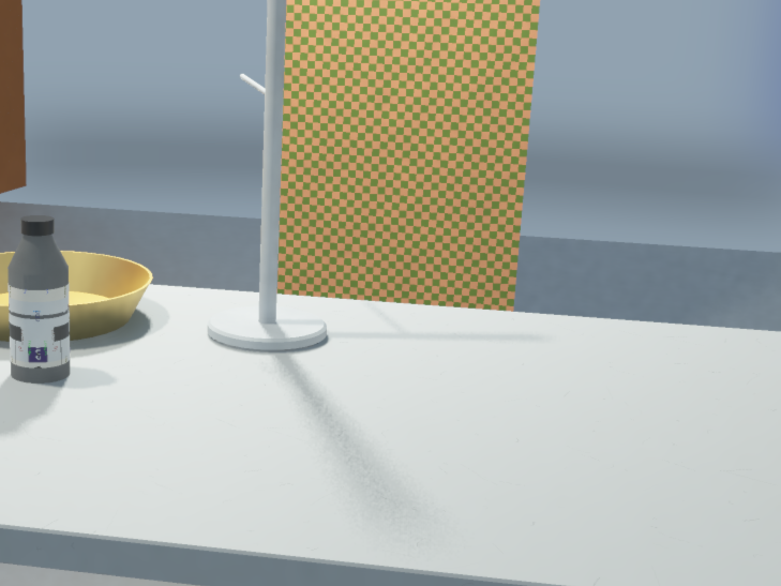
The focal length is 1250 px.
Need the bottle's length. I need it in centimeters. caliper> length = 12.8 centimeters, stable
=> 12.8 centimeters
